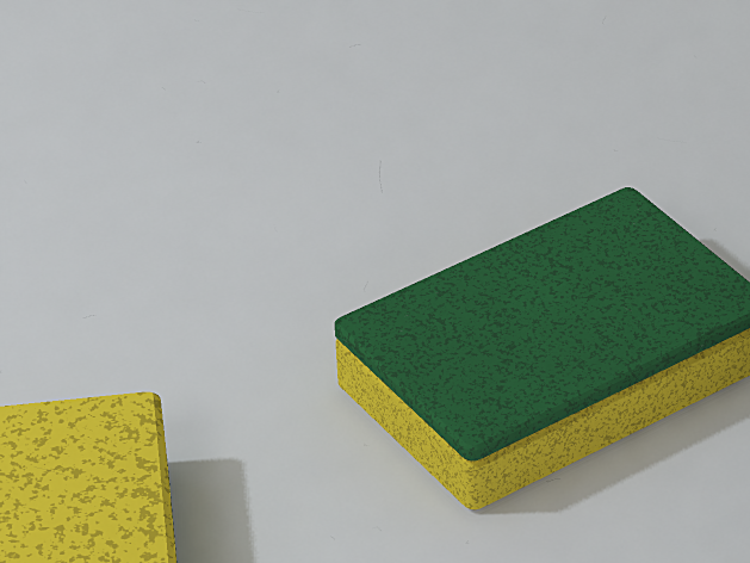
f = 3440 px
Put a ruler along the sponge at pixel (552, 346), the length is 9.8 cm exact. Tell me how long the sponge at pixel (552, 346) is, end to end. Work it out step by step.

Actual size = 9.8 cm (from the question)
Answer: 9.8 cm
